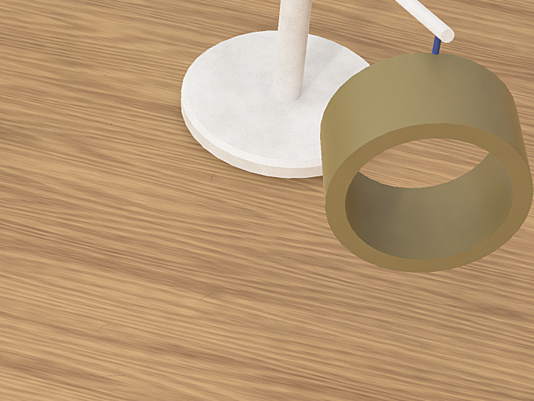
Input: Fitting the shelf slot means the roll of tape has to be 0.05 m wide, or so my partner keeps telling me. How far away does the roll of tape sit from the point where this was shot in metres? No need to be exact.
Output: Approx. 0.73 m
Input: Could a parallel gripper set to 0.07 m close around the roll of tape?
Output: No
